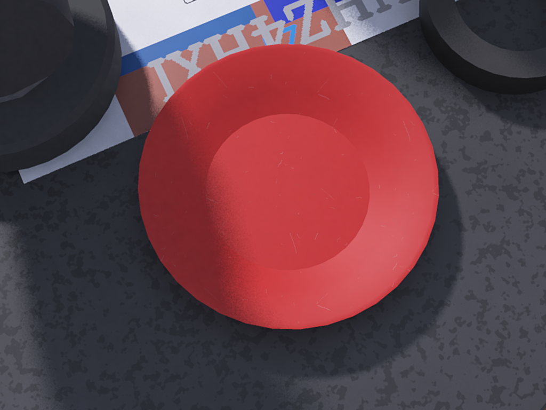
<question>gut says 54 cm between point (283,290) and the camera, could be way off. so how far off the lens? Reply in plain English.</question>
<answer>About 52.7 cm.</answer>
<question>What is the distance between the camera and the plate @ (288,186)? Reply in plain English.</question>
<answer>Maybe 55.2 cm.</answer>
